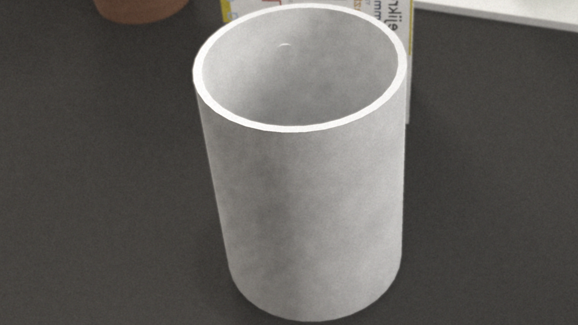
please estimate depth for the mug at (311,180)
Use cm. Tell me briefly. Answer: 29.5 cm.
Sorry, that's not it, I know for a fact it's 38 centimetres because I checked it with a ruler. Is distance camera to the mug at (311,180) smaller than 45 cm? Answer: yes
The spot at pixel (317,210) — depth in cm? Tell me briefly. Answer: The camera is 39.4 cm from the spot at pixel (317,210).
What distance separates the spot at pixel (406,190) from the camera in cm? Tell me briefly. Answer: That's 52 cm.
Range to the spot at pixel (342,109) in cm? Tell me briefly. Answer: 47.1 cm.
